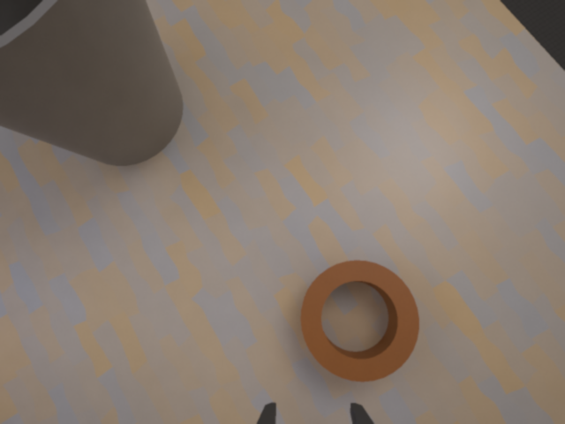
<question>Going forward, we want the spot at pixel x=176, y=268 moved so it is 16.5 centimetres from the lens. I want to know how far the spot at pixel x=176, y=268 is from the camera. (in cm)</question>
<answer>18.9 centimetres</answer>
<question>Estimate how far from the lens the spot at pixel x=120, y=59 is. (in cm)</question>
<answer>12.7 centimetres</answer>
